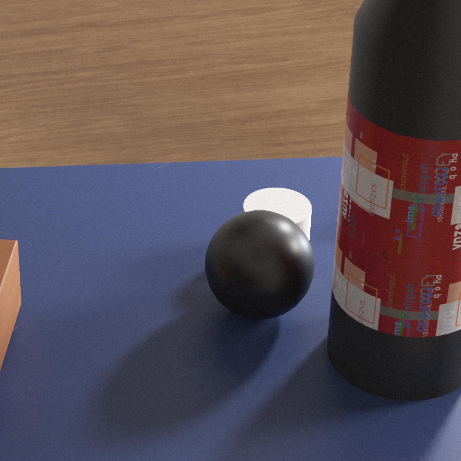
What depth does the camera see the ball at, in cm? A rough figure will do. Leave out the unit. 79
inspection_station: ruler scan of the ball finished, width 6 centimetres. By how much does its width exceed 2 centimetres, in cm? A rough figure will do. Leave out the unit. 4
